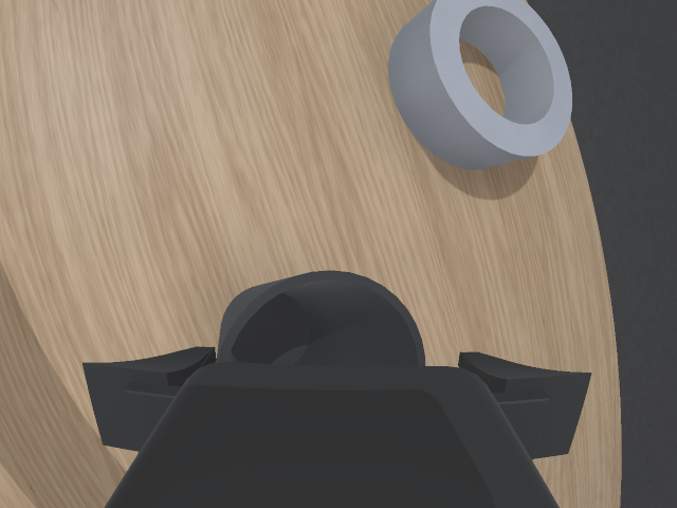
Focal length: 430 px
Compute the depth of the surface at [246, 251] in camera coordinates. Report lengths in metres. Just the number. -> 0.215
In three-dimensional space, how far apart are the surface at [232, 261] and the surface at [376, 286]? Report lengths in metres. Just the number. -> 0.101
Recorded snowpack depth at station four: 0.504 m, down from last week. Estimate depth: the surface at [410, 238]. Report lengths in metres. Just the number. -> 0.248
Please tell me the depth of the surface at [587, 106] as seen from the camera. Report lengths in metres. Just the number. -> 1.687
